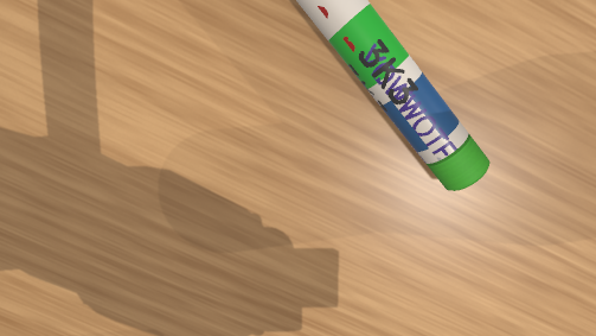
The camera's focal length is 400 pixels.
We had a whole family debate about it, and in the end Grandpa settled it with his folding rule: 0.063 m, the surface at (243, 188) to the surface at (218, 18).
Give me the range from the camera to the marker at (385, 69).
Along the camera's viewing axis, the marker at (385, 69) is 0.13 m out.
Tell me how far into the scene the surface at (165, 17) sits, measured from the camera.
Along the camera's viewing axis, the surface at (165, 17) is 0.145 m out.
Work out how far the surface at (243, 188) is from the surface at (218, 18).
The vector from the surface at (243, 188) to the surface at (218, 18) has a length of 0.063 m.
